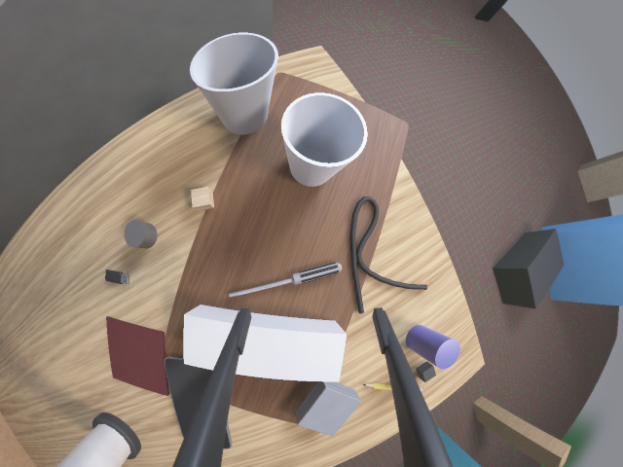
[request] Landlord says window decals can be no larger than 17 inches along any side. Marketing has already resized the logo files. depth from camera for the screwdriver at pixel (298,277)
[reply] Looks like 10.2 inches.
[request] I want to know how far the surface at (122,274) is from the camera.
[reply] Maybe 9.3 inches.
